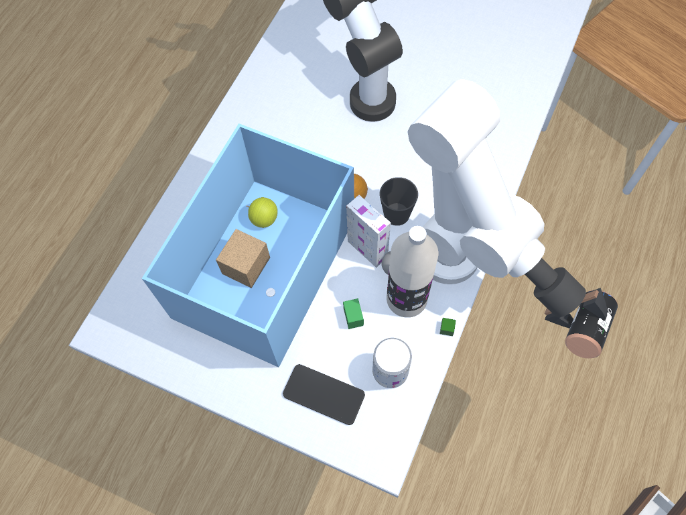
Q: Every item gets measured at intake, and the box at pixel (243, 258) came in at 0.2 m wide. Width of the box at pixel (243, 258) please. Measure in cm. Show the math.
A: Real size = 20.0 cm (given)
Answer: 20.0 cm
